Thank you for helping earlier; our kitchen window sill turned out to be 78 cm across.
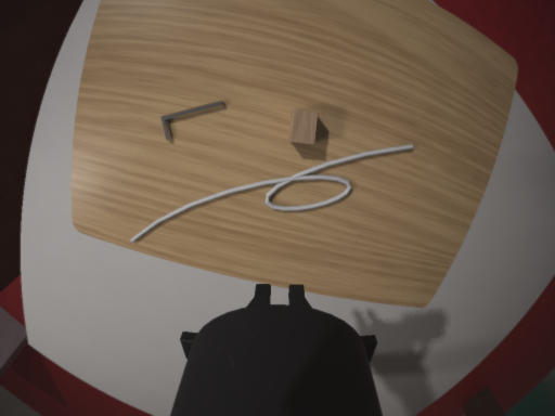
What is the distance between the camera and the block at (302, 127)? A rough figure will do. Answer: 27 cm
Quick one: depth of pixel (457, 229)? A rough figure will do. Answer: 34 cm
